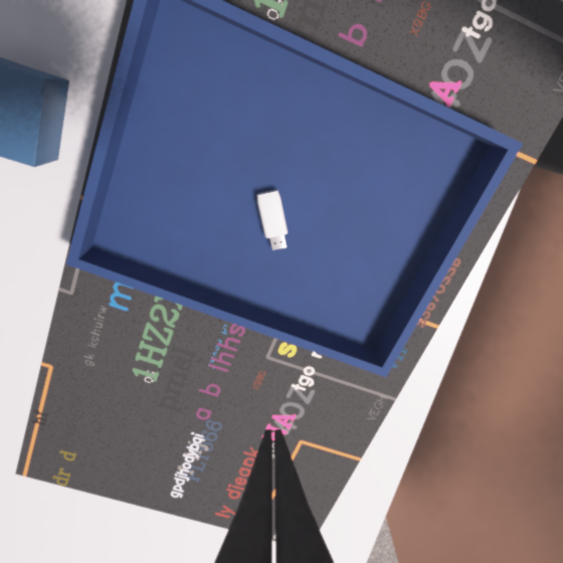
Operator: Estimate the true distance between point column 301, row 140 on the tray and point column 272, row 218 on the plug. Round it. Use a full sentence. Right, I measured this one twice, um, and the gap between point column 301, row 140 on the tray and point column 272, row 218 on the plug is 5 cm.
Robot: Point column 301, row 140 on the tray and point column 272, row 218 on the plug are 5 cm apart.
